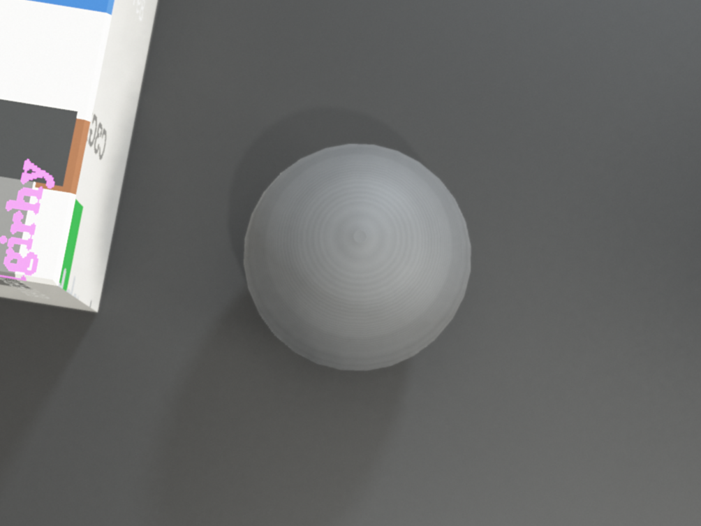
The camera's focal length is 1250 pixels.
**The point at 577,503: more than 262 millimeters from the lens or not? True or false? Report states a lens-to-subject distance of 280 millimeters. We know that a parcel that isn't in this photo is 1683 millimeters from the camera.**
True

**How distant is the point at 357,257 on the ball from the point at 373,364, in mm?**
Straight line: 27 millimeters.

